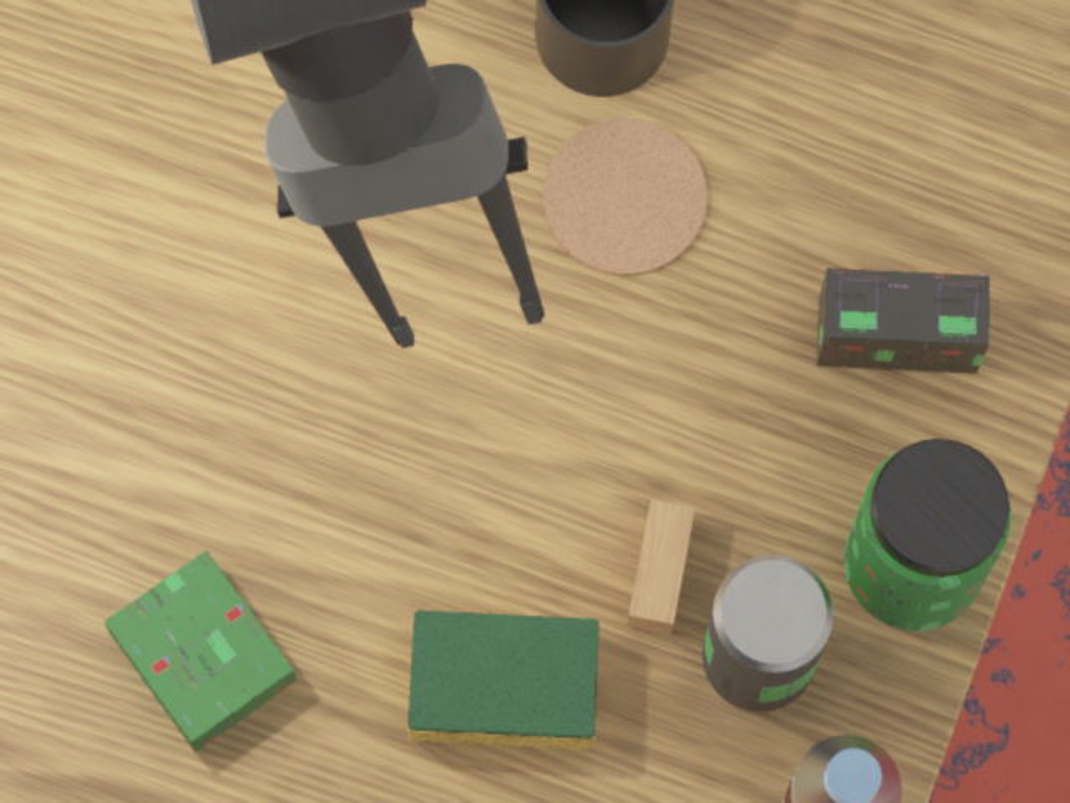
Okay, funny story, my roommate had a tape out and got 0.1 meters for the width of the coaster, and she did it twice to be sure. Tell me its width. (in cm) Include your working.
Physical size = 10.0 cm (as stated)
So the width is 10.0 cm.
